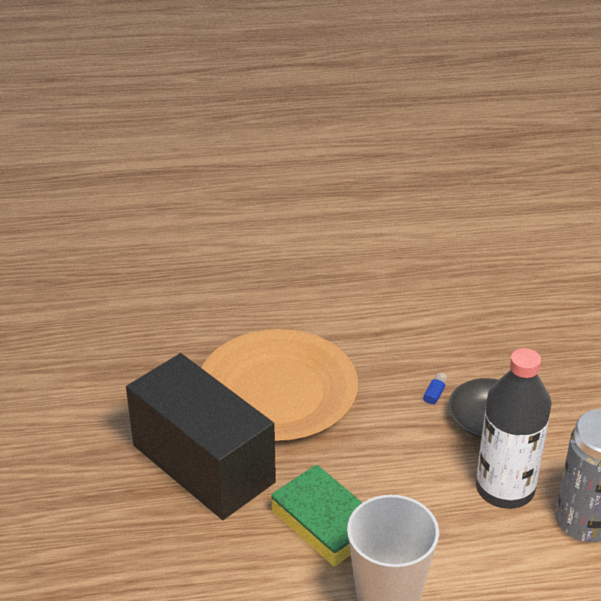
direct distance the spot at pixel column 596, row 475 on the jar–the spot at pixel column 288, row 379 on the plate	0.42 m
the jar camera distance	1.21 m
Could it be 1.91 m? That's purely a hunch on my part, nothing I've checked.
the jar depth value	1.21 m
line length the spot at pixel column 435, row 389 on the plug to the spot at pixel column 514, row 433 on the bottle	0.21 m
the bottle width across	0.06 m
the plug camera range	1.44 m
